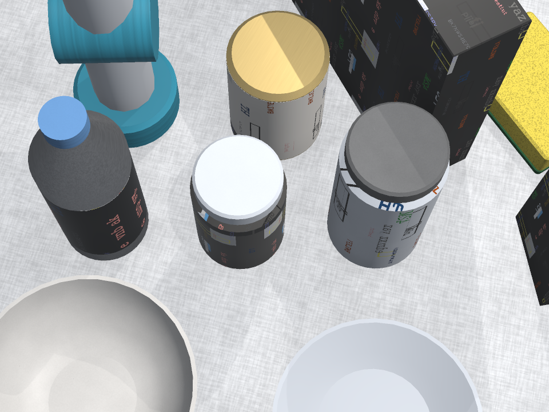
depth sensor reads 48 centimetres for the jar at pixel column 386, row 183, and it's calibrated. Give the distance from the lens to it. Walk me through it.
Depth ≈ 48.0 cm (given)
No estimate is needed, so the answer is 48.0 cm.
